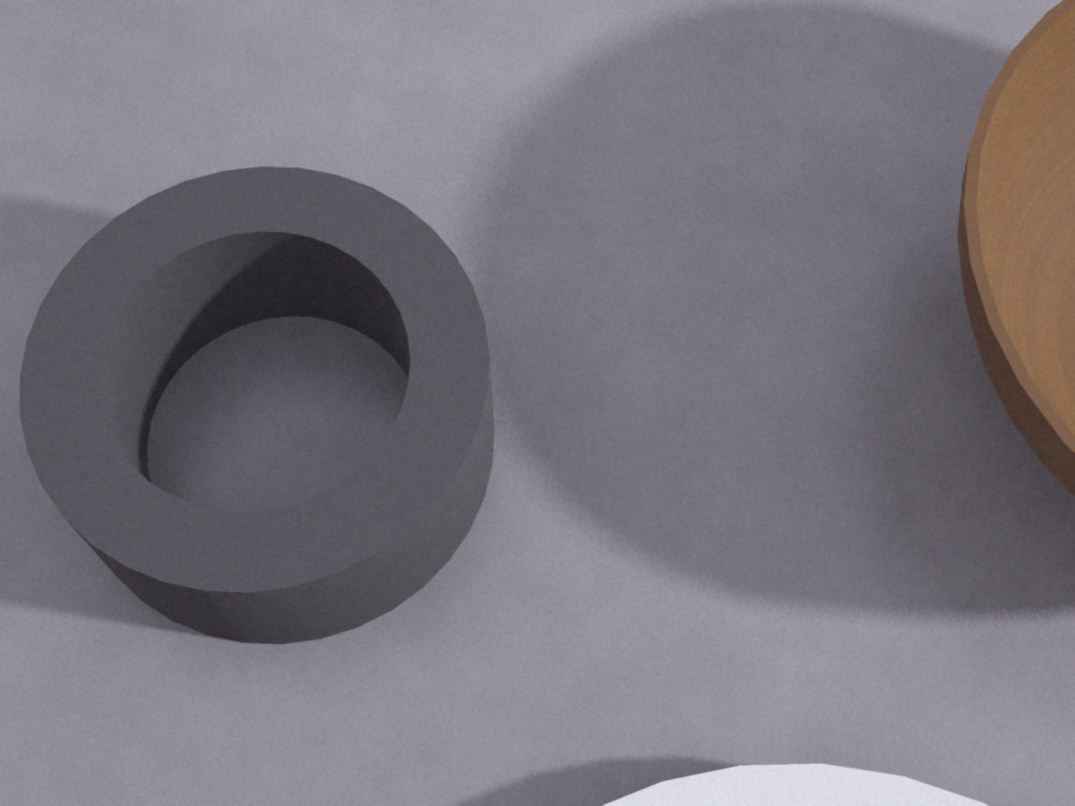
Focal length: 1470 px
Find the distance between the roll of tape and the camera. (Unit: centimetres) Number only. 39.6
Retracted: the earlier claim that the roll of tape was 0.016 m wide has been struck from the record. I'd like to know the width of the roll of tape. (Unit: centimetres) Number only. 11.4
